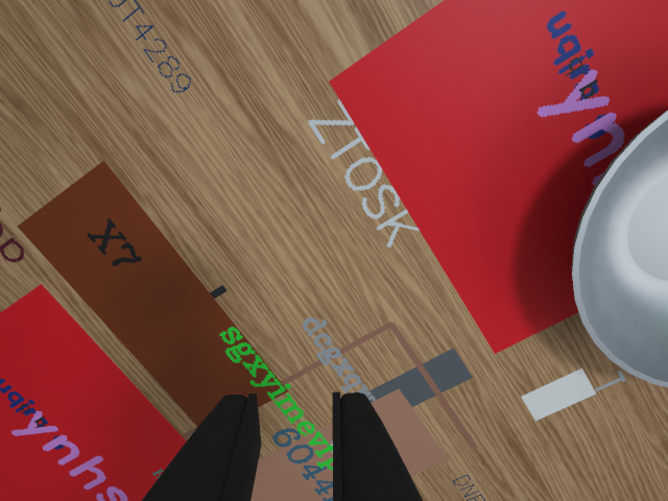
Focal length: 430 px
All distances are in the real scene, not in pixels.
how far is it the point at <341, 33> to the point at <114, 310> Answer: About 8.2 inches.
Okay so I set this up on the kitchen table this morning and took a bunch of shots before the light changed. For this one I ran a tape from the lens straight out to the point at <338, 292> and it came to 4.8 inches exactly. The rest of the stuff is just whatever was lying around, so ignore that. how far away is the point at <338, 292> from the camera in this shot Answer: 4.8 inches.
